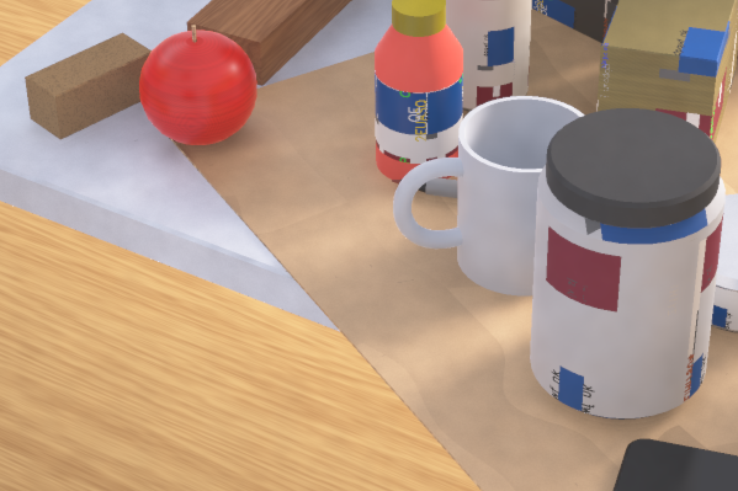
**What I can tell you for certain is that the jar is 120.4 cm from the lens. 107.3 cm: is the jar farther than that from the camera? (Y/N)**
Y.

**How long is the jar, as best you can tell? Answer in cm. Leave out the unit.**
18.5

